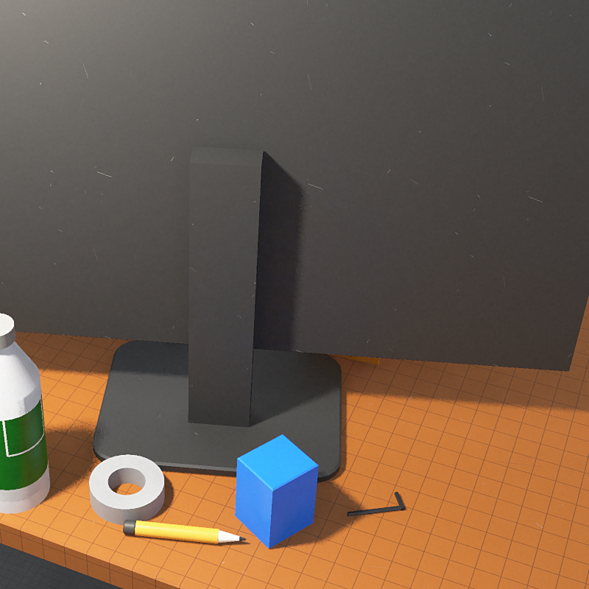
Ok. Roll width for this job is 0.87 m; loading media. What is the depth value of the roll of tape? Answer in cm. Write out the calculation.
Actual span ≈ 6.2 cm
Edges: (90, 489), (163, 489)
Span in the image = 163 - 90 = 73 px
Focal length ≈ 1170 px
Depth = focal length · actual span / span in the image = 1170 · 6.2 / 73 = 99.4 cm
